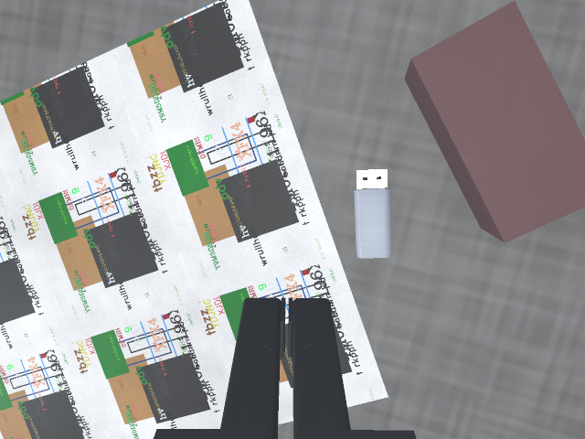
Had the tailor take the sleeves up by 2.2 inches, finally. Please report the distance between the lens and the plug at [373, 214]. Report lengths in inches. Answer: 8.5
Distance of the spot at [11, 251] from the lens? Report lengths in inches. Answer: 10.3
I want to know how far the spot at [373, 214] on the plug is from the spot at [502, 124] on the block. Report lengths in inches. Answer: 2.7
